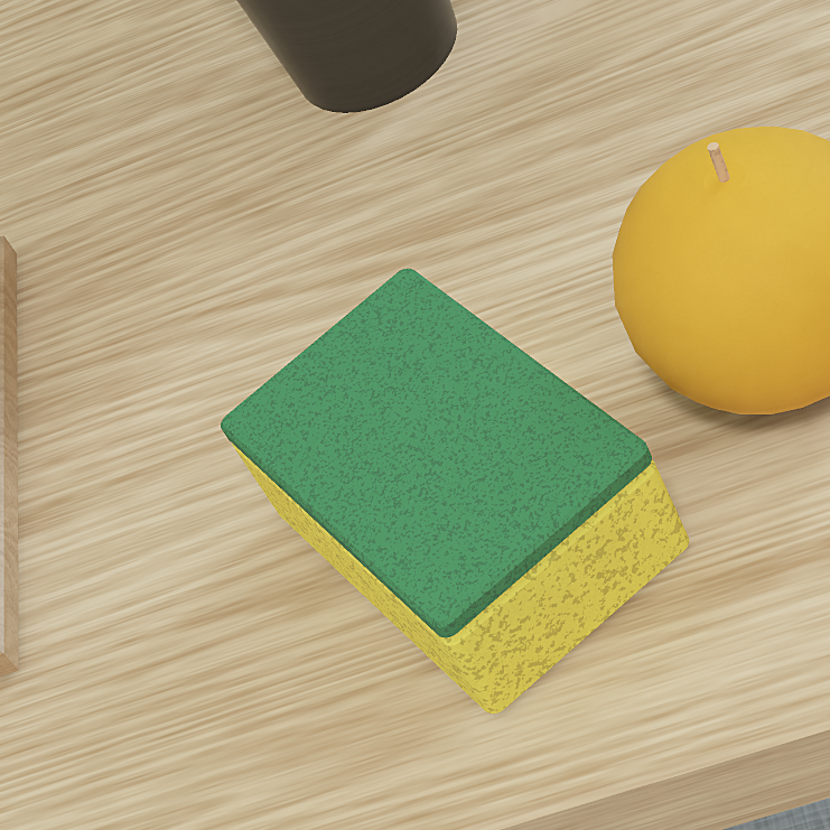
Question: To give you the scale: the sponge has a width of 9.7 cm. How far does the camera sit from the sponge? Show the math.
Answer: Actual size = 9.7 cm (your figure)
Edge pixels: (355, 587), (556, 376)
Size in the image = √((556 - 355)² + (587 - 376)²) = 291 px
Focal length ≈ 2220 px
Distance = focal length × actual size / size in the image = 2220 × 9.7 / 291 = 74.0 cm
